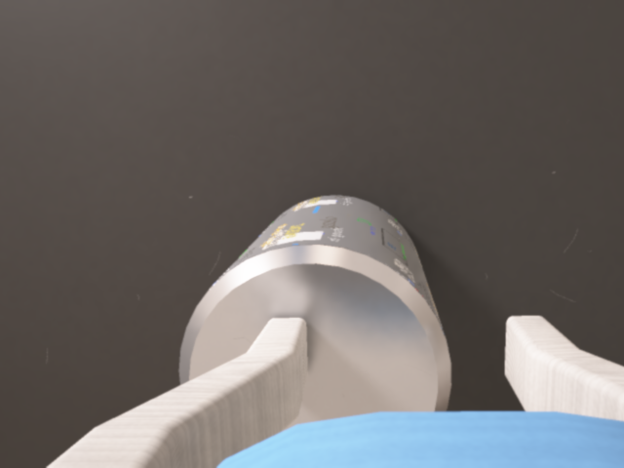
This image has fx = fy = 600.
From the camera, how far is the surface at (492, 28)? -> Roughly 241 millimetres.
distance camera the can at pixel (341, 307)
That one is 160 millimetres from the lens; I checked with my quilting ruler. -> 160 millimetres.
